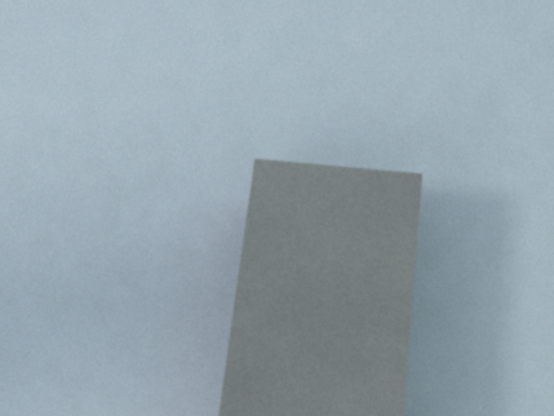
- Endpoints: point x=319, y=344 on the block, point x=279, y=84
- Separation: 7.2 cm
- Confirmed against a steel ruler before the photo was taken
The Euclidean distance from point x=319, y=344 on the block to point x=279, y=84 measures 7.2 cm.
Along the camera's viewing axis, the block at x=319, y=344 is 24.6 cm out.
